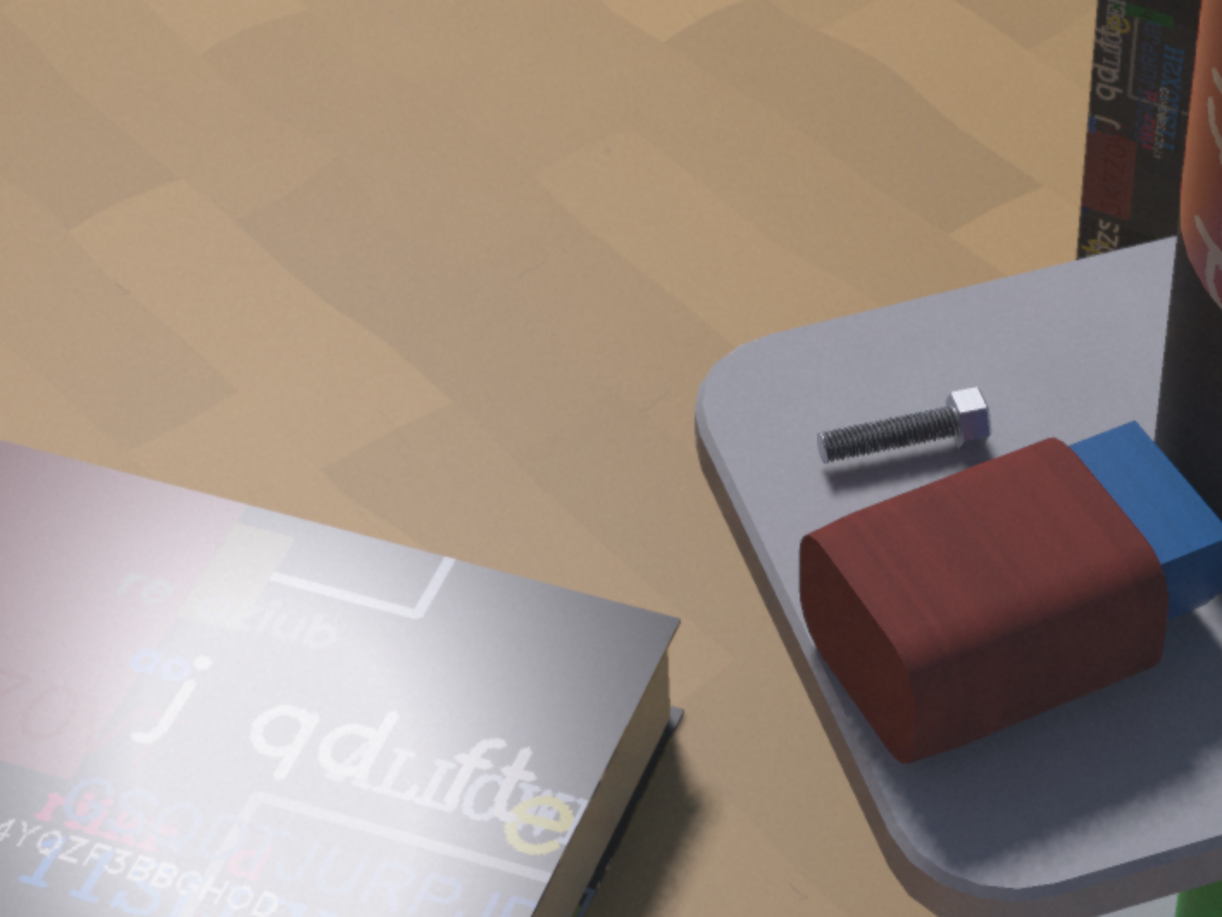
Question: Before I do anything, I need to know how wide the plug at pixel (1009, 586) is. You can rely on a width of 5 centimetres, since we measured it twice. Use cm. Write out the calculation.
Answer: Real size ≈ 5.0 cm (from the question)
Answer: 5.0 cm
